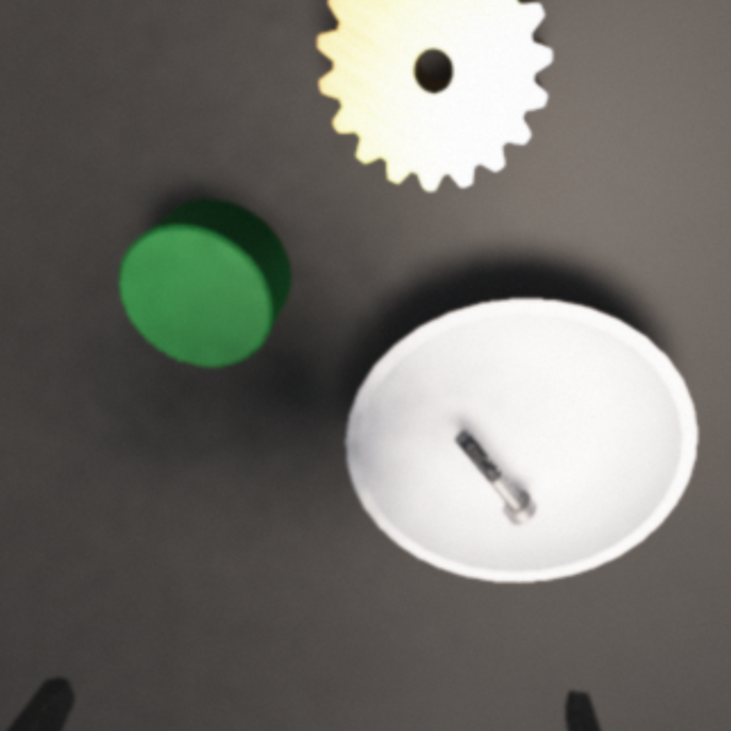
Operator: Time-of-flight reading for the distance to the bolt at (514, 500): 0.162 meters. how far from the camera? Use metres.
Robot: 0.162 meters.
